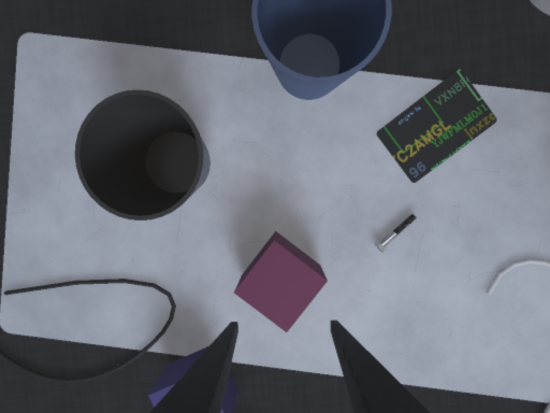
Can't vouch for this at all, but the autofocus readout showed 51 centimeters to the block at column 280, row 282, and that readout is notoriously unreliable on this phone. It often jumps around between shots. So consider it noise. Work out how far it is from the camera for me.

25.5 centimeters

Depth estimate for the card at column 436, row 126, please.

29.1 centimeters

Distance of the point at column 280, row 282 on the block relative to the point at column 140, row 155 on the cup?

15.3 centimeters

